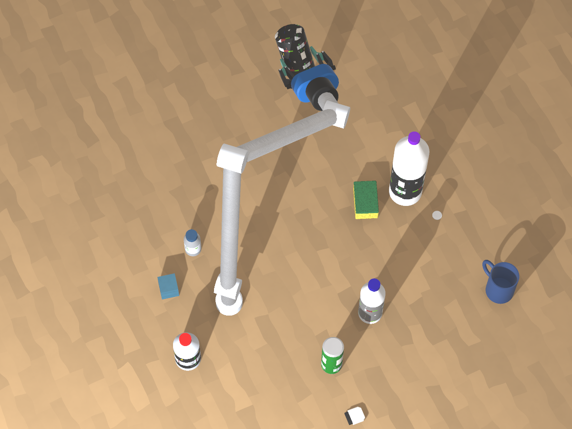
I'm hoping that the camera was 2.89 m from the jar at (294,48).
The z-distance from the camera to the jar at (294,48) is 4.01 m.
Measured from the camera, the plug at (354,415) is 4.05 m away.
